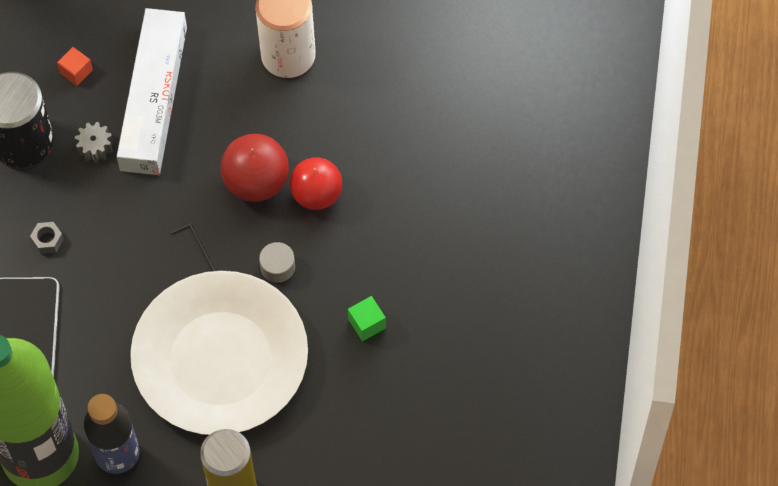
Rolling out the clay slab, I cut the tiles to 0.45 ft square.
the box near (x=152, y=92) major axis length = 0.7 ft
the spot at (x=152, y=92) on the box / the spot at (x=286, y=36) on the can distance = 0.6 ft
